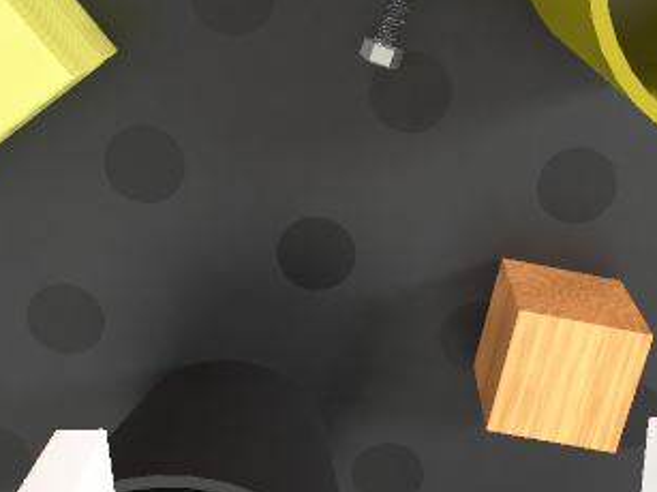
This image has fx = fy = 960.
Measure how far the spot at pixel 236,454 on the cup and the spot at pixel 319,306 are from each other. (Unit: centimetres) 6.5 centimeters
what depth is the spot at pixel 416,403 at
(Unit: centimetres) 29 centimeters
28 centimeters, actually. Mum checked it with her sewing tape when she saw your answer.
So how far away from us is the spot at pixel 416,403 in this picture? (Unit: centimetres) 28 centimeters
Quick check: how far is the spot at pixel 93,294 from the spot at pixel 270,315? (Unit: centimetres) 5 centimeters
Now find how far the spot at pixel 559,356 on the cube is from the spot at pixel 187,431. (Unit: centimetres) 9.1 centimeters
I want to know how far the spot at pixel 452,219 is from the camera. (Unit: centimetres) 25.9 centimeters
